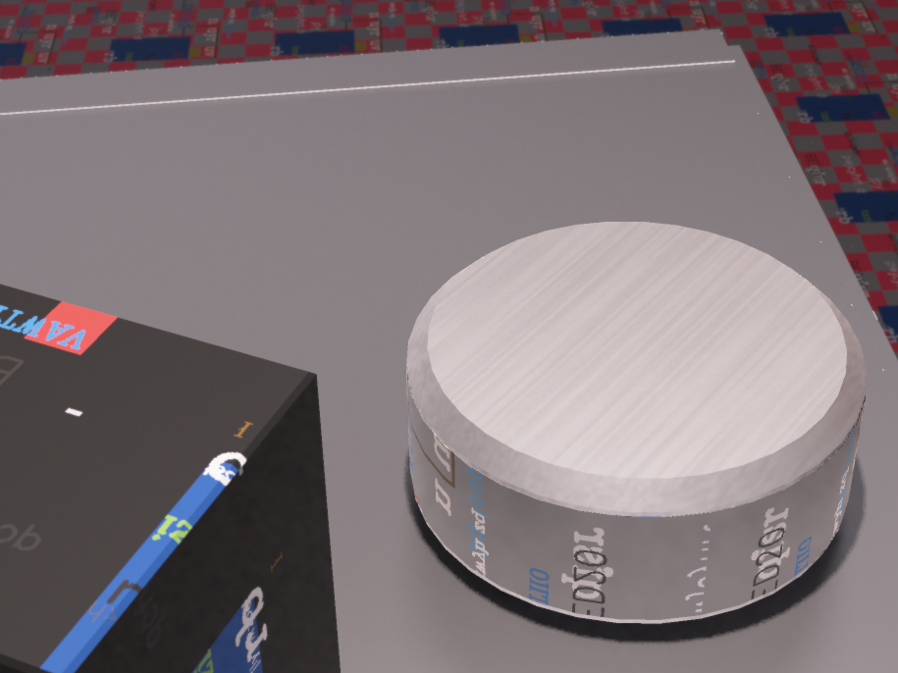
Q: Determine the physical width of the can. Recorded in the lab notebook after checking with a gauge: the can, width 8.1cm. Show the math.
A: Physical size: about 8.1 cm (from the question)
So the width is 8.1 cm.
